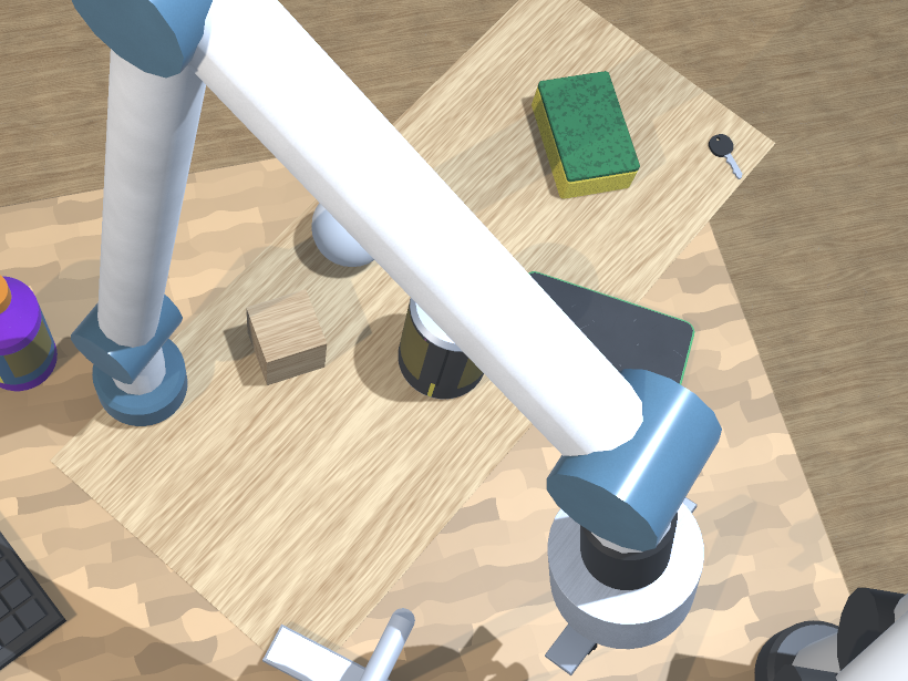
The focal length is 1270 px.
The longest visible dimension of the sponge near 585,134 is 10.8cm.
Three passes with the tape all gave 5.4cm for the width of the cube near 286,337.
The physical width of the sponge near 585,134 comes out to 7.2cm.
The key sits 114.1cm from the camera.
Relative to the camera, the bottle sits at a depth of 93cm.
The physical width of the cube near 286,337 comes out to 5.4cm.
